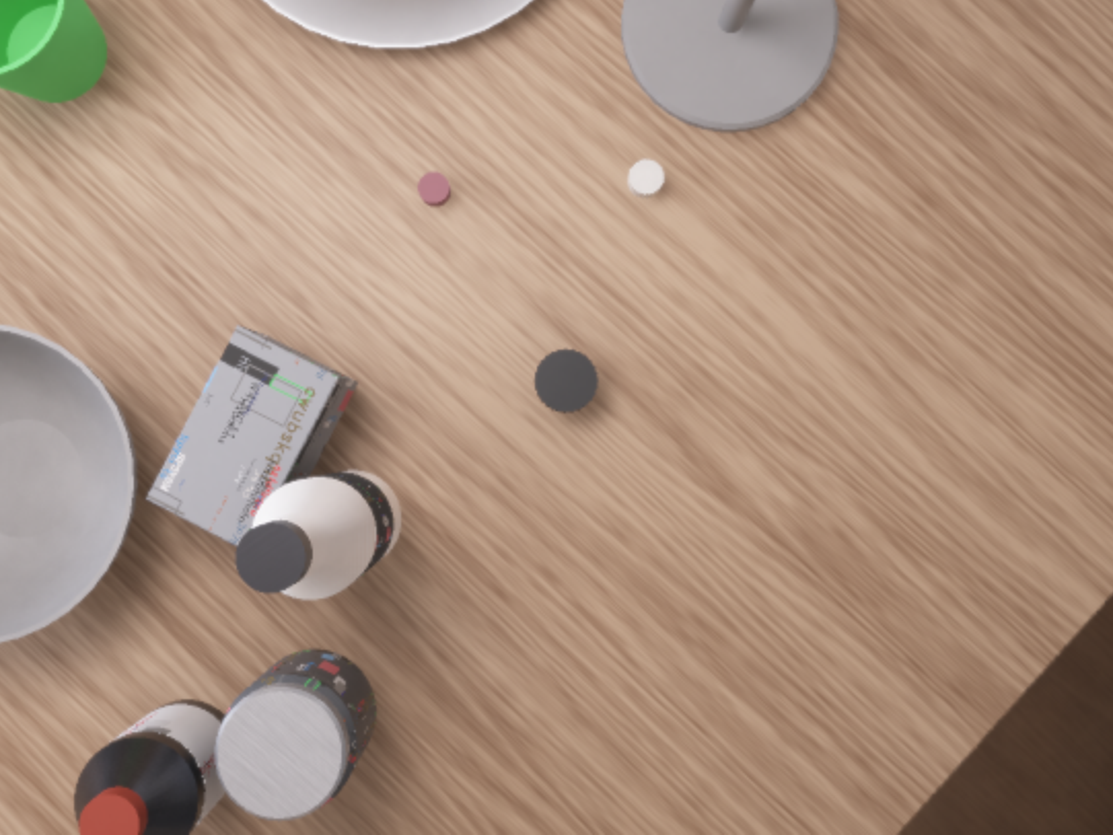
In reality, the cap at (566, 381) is 3.6 cm wide.
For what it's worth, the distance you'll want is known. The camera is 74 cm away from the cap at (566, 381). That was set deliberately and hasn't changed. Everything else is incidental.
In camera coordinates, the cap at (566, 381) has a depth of 74 cm.
